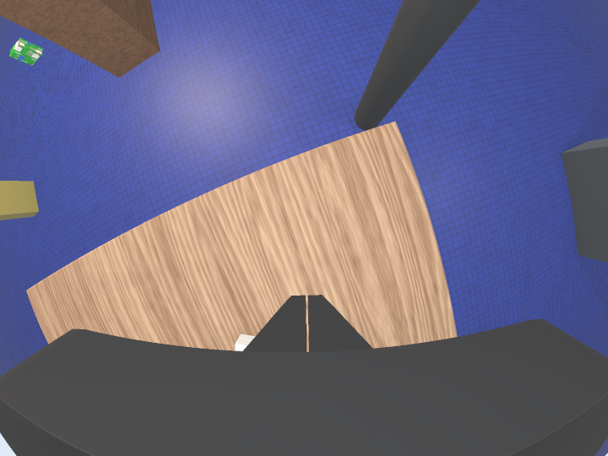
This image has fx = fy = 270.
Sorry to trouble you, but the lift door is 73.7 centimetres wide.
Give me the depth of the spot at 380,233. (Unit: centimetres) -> ~24.5 centimeters
